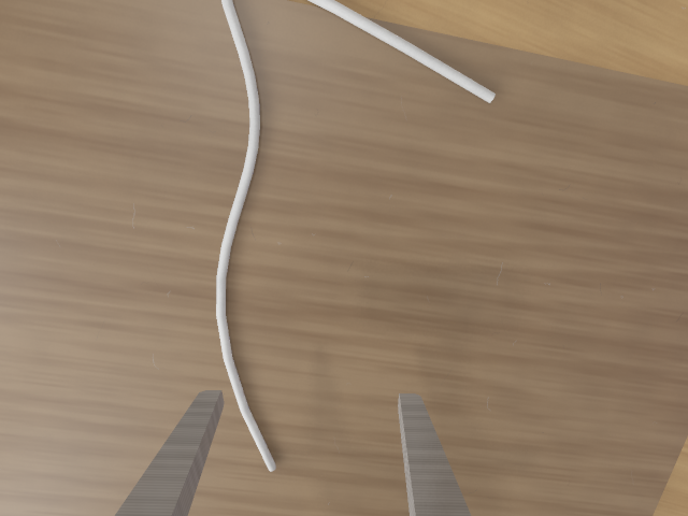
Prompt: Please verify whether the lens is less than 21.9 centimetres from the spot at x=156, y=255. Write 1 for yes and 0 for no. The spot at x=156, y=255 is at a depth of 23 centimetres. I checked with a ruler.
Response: 0

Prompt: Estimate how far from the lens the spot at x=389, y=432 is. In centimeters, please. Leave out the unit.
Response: 26.8

